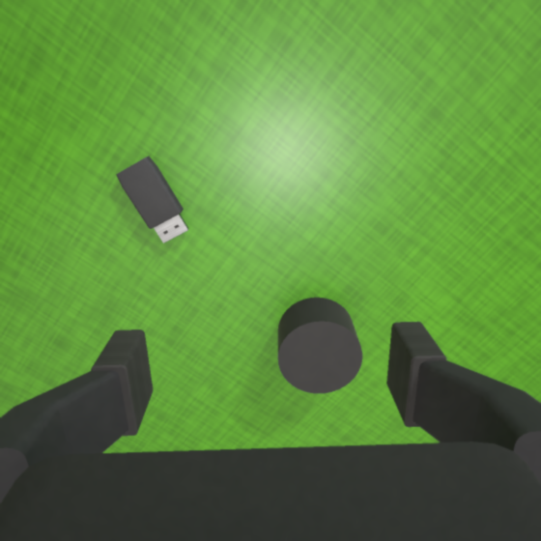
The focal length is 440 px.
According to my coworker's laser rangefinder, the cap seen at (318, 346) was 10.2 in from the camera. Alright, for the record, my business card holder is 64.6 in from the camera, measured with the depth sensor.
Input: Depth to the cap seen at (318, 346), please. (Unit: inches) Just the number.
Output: 10.2
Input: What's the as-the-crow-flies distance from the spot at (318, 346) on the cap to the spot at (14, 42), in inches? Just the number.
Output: 9.3
